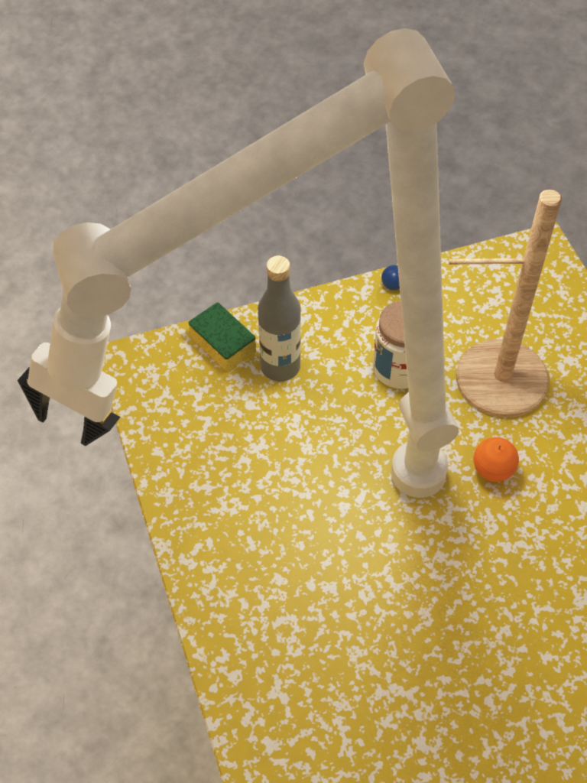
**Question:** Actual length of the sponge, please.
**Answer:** 0.3 feet.

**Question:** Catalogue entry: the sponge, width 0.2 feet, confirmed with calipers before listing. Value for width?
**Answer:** 0.2 feet

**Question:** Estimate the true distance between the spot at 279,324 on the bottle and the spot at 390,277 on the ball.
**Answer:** I get 0.8 feet.

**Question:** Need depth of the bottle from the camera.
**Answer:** That's 4.7 feet.

